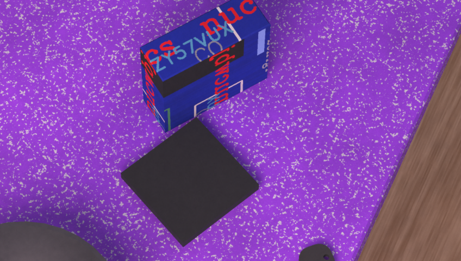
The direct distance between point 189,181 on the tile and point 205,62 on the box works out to 84 millimetres.
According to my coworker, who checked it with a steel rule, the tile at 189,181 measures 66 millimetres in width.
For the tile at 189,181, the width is 66 millimetres.
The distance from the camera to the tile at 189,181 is 1181 millimetres.
